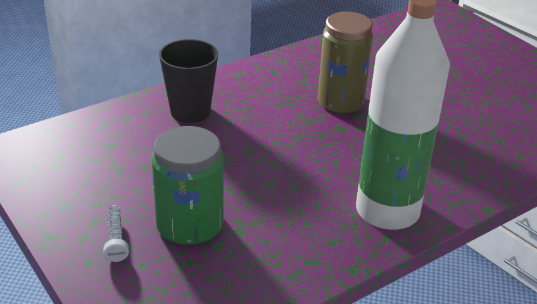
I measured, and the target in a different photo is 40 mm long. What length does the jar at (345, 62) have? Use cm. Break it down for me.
Depth ≈ 123.1 cm
Endpoints: (338, 112), (350, 12)
Size in the image = √((350 − 338)² + (112 − 12)²) = 101 px
Focal length ≈ 790 px
Physical size = depth × size in the image / focal length = 123.1 × 101 / 790 = 15.7 cm
